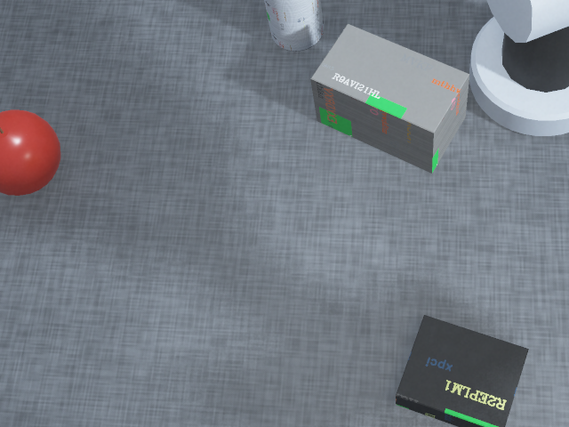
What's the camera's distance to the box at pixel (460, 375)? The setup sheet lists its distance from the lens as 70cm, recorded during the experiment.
70cm.
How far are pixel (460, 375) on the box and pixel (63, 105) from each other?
Around 42.6cm.
